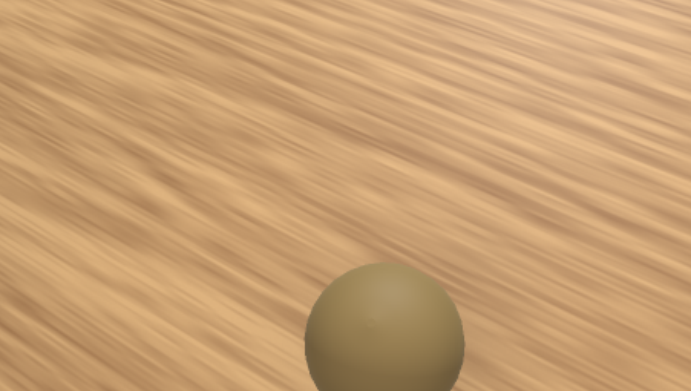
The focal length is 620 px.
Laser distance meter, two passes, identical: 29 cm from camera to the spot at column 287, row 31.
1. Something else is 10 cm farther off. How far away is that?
That comes to 39 cm.
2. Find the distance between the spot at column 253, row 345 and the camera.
The camera is 22.8 cm from the spot at column 253, row 345.
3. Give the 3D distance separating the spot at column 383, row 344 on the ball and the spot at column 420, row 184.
It comes to 8.9 cm.
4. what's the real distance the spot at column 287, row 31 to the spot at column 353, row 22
It comes to 3 cm.
